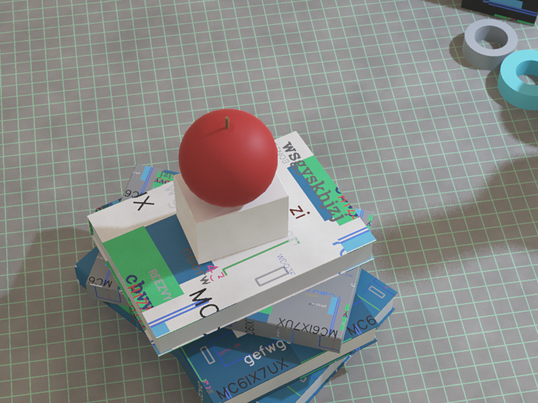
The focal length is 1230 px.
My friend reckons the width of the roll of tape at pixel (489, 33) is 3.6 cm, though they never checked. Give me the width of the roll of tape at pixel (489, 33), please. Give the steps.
Depth ≈ 115.9 cm
Opposite edges: (464, 39), (515, 49)
Span in the image = sqrt((515 - 464)^2 + (49 - 39)^2) = 52 px
Physical span = depth * span in the image / focal length = 115.9 * 52 / 1230 = 4.9 cm
